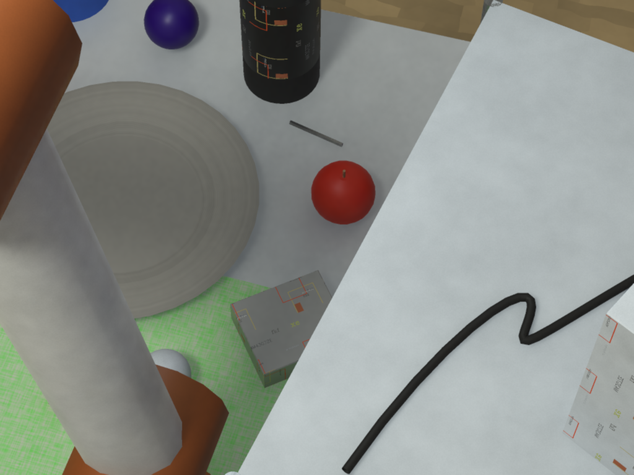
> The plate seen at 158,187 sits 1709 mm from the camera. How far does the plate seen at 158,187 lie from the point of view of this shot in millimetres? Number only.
1709
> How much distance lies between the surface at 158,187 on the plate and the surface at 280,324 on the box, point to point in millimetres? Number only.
230
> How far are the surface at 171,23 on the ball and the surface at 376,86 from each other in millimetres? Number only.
244
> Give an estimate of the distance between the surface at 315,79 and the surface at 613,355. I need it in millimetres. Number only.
812
